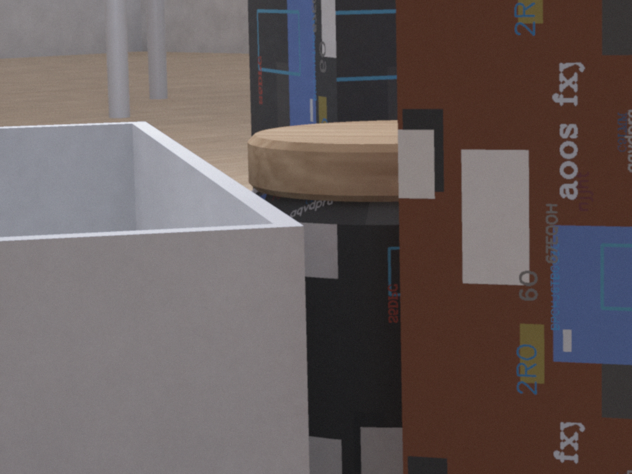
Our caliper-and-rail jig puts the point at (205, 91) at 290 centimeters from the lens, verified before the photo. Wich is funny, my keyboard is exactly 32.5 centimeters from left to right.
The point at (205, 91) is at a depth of 290 centimeters.
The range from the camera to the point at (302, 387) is 36.8 centimeters.
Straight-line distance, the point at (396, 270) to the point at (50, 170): 23 centimeters.
